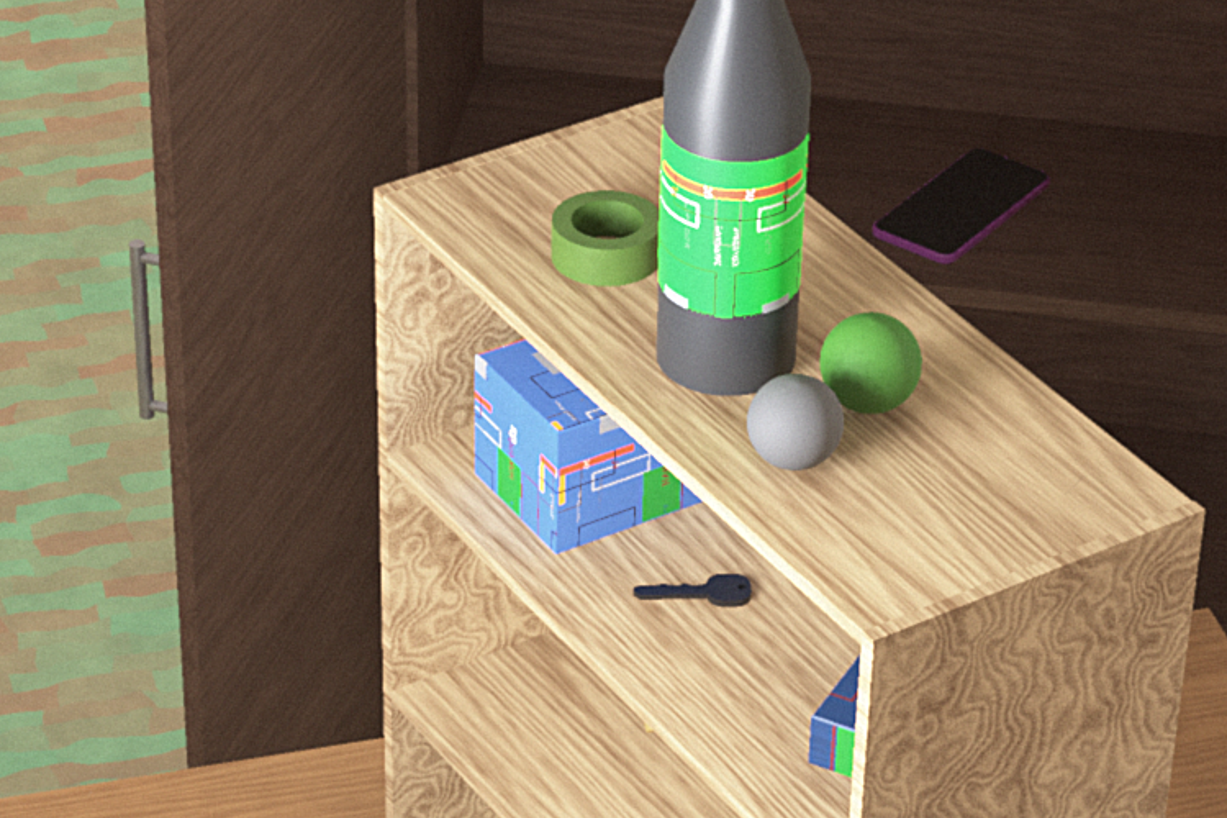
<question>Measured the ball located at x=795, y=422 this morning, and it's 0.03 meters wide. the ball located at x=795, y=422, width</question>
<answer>0.03 meters</answer>
